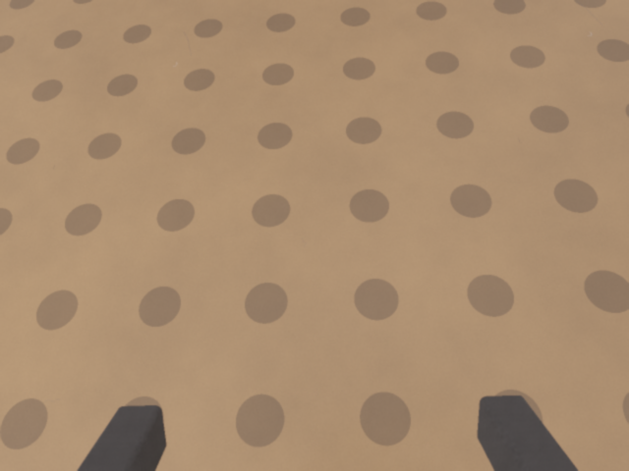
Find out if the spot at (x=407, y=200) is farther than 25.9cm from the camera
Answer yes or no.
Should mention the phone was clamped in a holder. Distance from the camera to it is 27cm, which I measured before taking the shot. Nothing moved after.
Yes.

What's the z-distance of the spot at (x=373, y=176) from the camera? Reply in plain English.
28.1cm.

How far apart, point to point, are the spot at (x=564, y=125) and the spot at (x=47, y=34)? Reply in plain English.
I get 41cm.

